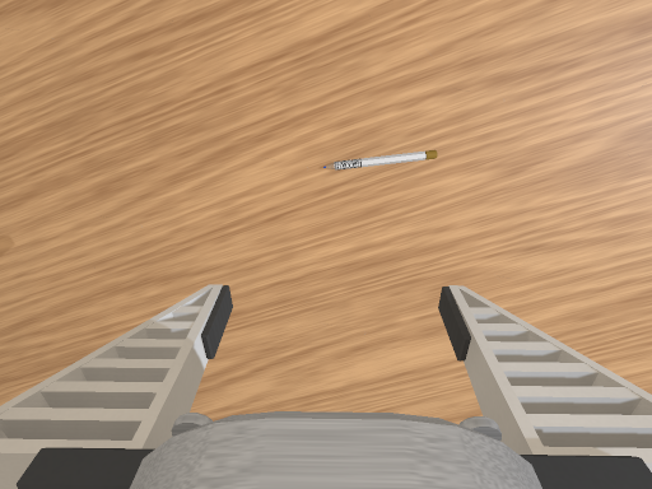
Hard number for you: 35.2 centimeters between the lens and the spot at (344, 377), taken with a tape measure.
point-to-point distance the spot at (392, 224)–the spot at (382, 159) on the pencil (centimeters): 5.6
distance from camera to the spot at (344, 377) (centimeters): 35.2
